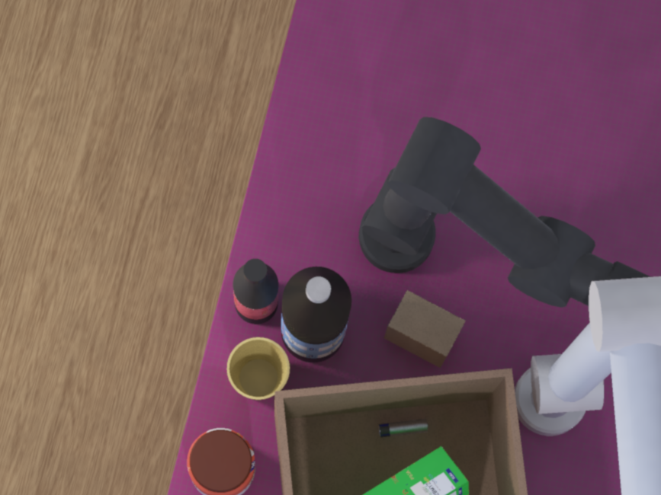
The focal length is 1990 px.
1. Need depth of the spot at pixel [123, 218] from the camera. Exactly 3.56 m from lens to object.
3.56 m
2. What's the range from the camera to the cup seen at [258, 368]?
2.73 m
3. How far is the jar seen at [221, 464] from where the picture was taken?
2.61 m
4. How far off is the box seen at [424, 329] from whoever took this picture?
2.65 m
